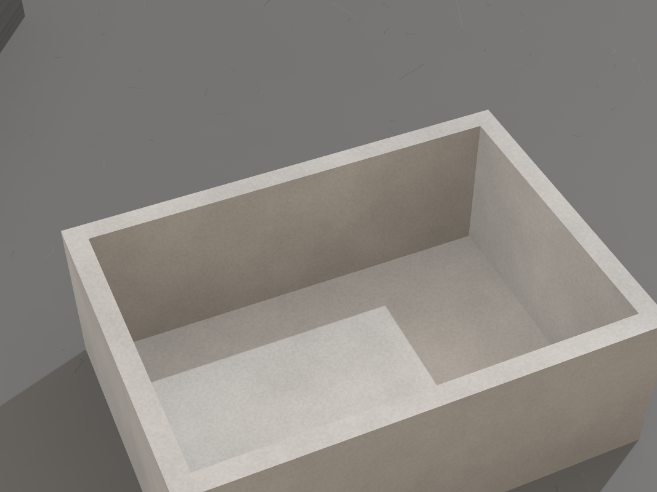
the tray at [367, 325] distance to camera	345 millimeters.
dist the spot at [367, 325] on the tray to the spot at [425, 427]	74 millimeters.
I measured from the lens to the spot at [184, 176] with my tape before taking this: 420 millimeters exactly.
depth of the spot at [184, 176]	420 millimeters.
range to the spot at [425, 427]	291 millimeters.
